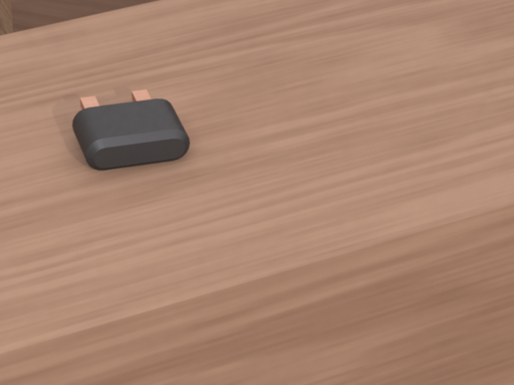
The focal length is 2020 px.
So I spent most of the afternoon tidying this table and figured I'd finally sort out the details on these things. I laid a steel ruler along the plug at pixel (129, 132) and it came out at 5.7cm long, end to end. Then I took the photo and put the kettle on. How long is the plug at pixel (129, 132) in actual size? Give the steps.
Physical span = 5.7 cm (given)
Answer: 5.7 cm
